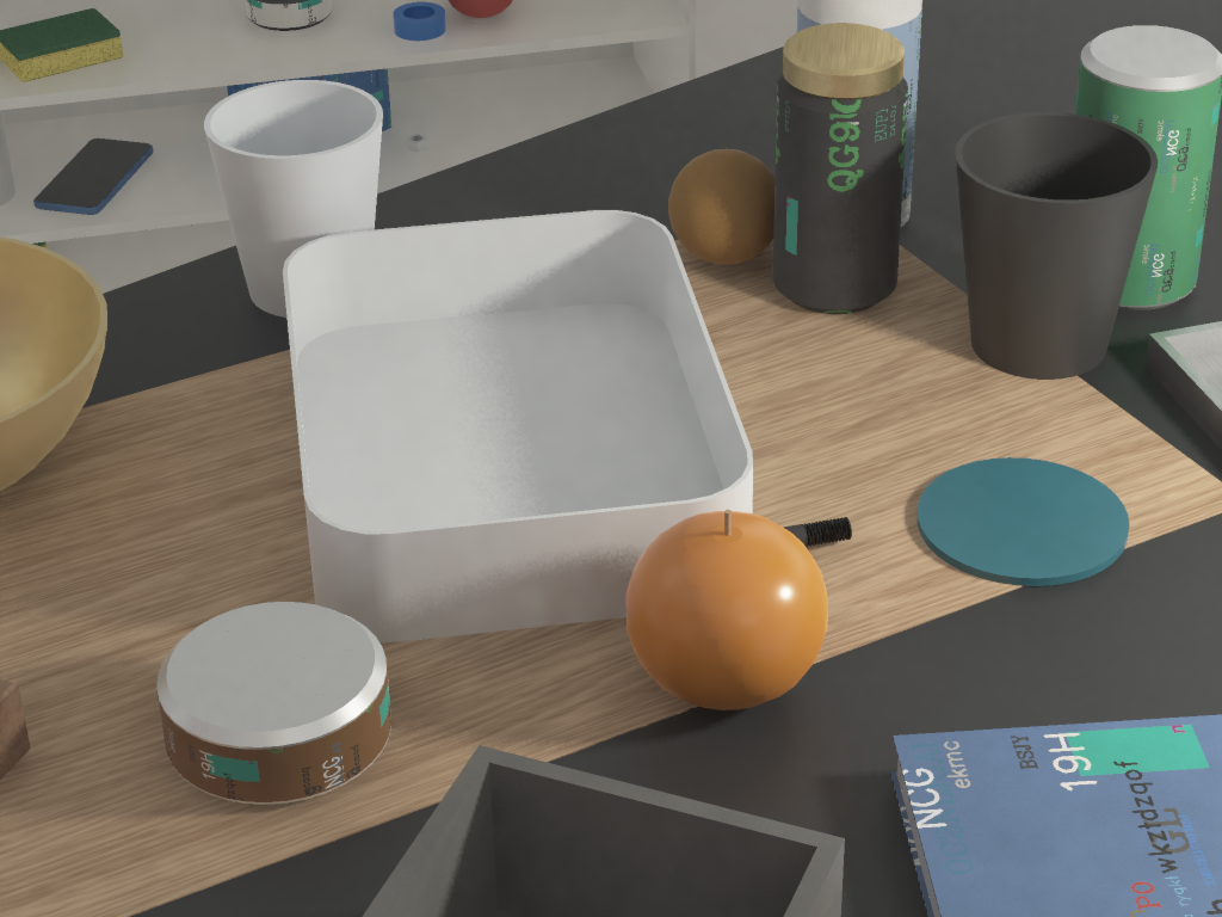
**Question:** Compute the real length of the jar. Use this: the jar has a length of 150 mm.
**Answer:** 150 mm.

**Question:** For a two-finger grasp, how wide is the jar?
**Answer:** 65 mm.

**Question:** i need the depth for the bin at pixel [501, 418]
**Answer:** 1228 mm.

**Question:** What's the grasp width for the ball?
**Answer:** 57 mm.

